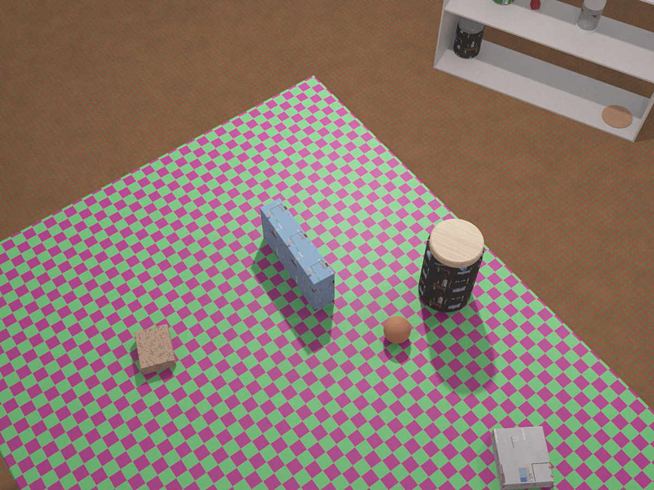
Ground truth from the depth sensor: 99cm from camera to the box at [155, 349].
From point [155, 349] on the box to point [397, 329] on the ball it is 31.2cm.
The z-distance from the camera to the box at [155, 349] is 99cm.
